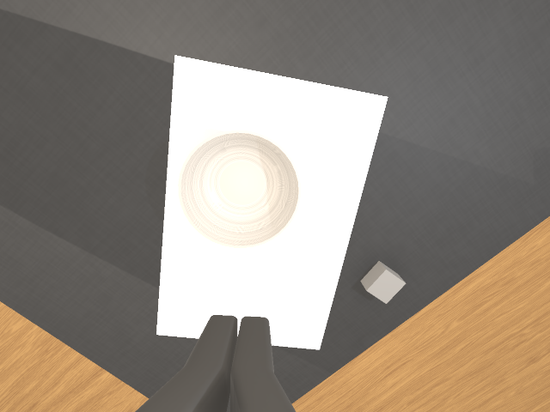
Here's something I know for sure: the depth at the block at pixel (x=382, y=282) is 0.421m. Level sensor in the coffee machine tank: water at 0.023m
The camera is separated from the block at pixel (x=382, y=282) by 0.421m.
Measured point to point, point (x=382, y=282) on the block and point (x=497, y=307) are 1.511m apart.
